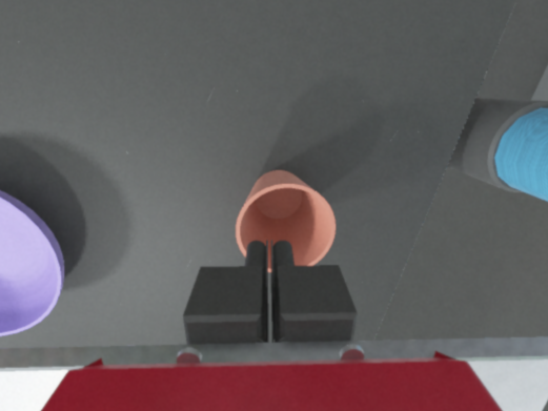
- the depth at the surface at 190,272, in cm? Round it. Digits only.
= 34
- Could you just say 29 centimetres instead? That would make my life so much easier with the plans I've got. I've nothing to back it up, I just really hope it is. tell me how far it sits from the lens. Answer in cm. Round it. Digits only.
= 34
